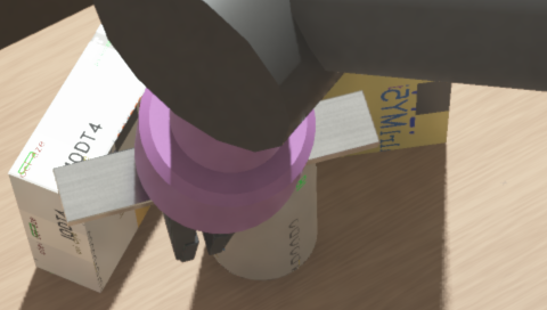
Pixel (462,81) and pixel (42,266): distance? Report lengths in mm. 442 mm
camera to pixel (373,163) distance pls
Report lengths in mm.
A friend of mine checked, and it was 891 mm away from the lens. From what you told me, 891 mm.
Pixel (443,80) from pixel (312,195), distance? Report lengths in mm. It comes to 365 mm.
